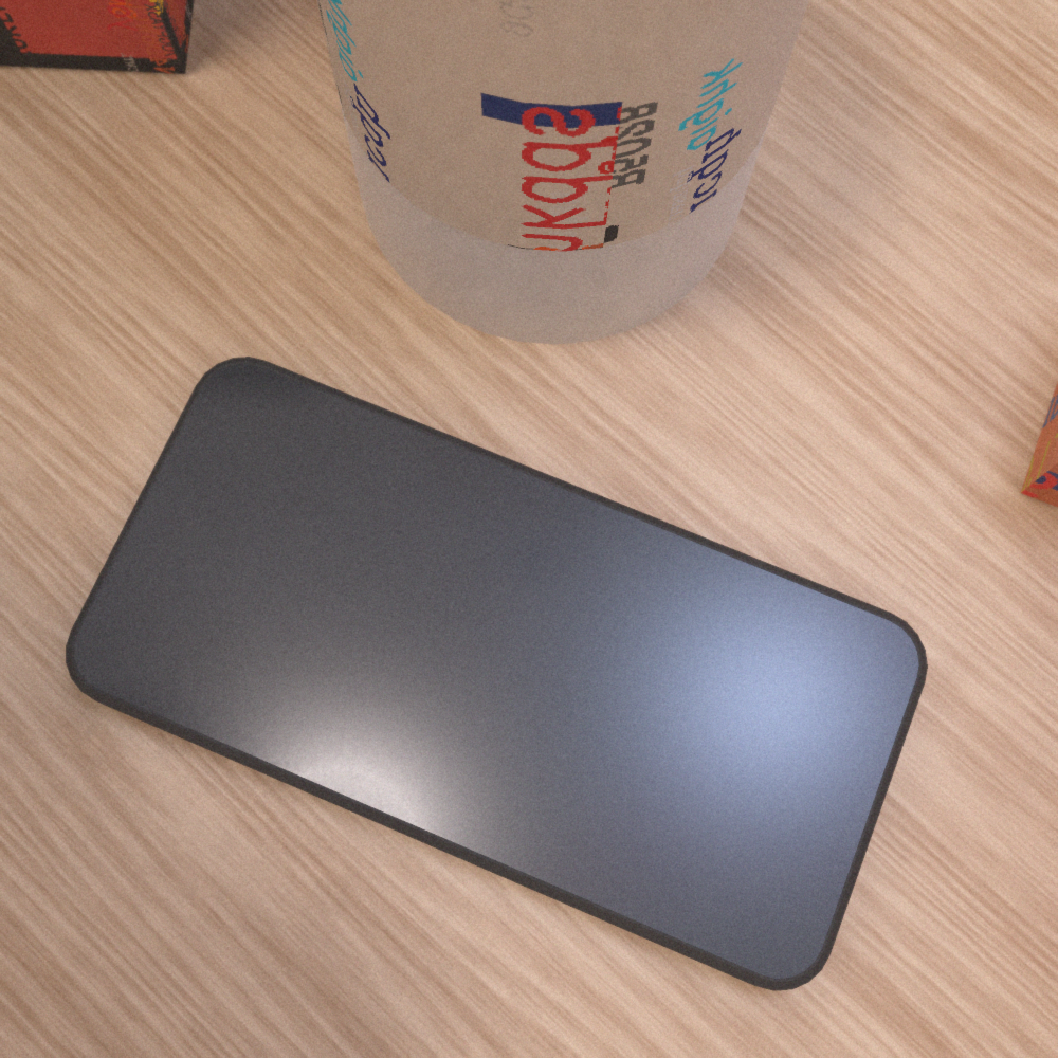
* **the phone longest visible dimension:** 14 cm
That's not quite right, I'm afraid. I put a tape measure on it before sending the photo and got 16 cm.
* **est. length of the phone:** 16 cm
